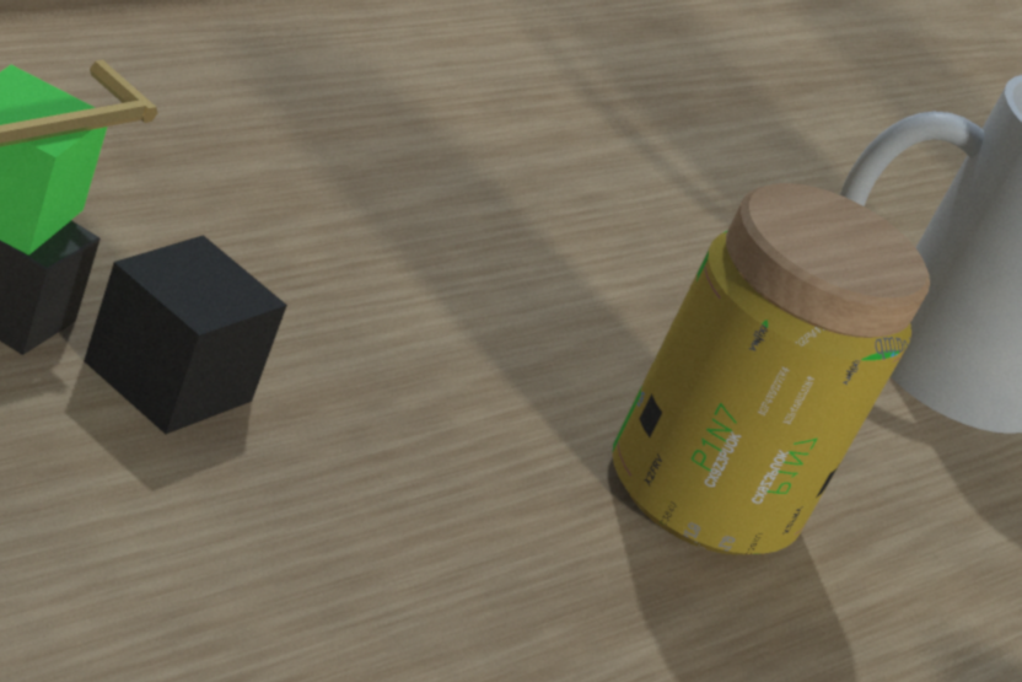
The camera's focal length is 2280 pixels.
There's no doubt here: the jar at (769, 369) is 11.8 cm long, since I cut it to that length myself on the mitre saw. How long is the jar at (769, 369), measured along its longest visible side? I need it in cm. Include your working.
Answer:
True size ≈ 11.8 cm (as stated)
No estimate is needed, so the answer is 11.8 cm.
